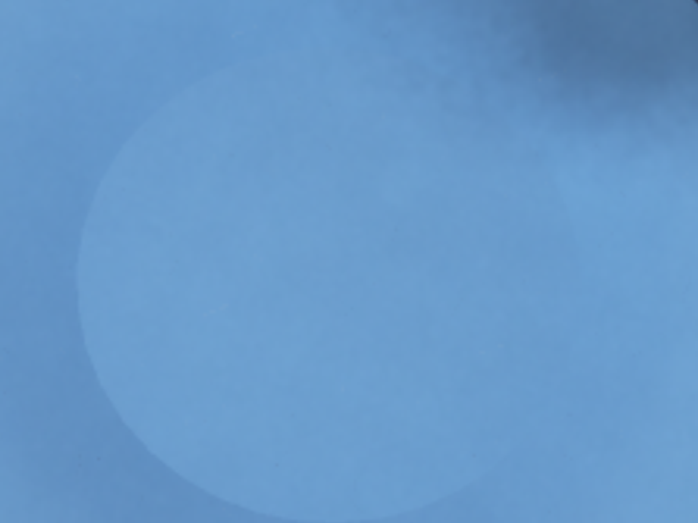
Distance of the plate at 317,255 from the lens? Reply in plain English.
26 centimeters from the camera.
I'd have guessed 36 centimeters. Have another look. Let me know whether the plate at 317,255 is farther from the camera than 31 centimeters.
no
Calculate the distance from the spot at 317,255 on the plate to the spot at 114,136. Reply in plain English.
Close to 5 centimeters.
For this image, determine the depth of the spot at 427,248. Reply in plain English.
26 centimeters.
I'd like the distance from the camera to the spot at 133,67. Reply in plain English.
The spot at 133,67 sits about 25 centimeters away.
